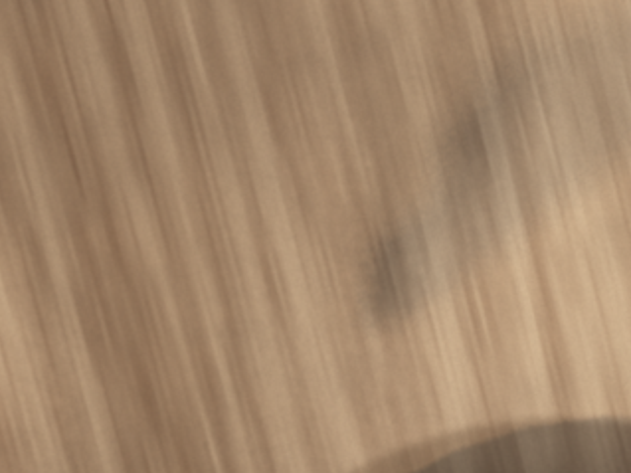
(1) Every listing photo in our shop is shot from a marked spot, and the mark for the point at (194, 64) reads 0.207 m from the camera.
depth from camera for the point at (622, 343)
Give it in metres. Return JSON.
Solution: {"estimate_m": 0.213}
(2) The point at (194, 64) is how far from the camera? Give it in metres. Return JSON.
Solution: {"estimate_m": 0.207}
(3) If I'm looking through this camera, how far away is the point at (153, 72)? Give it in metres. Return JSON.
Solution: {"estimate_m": 0.206}
